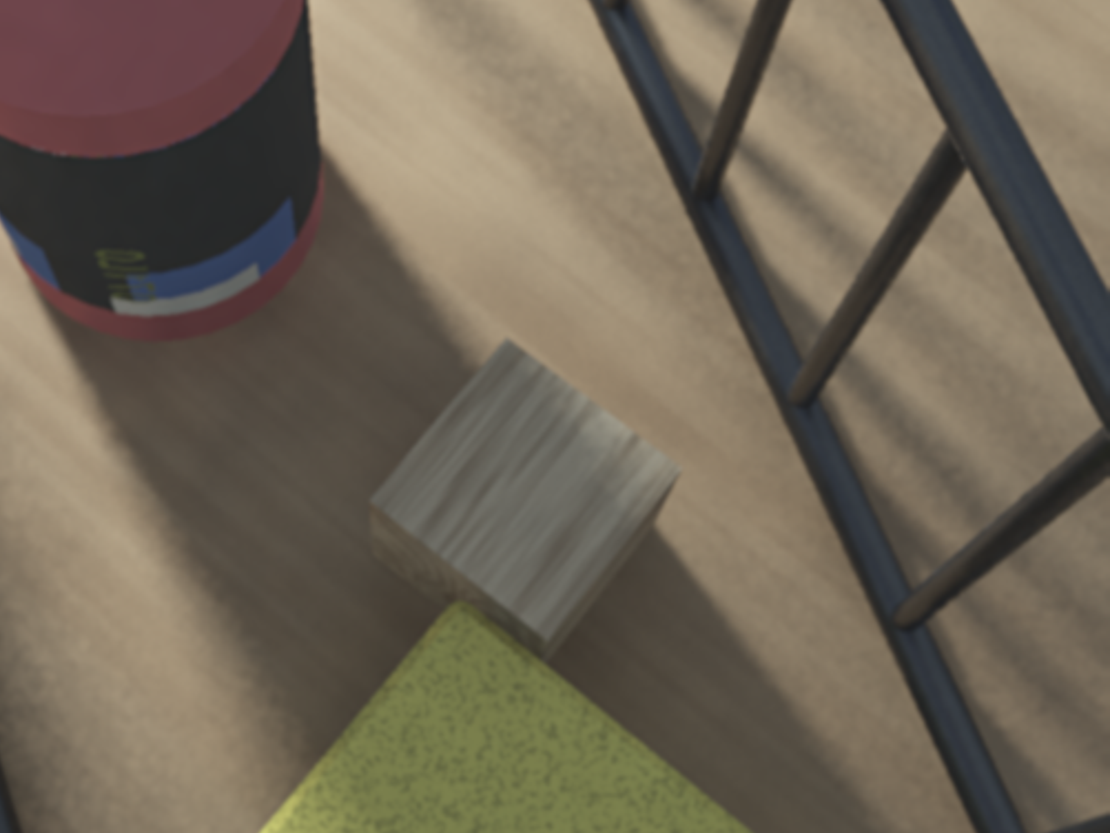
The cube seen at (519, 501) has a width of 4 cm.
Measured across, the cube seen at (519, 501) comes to 4 cm.
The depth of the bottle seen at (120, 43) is 28 cm.
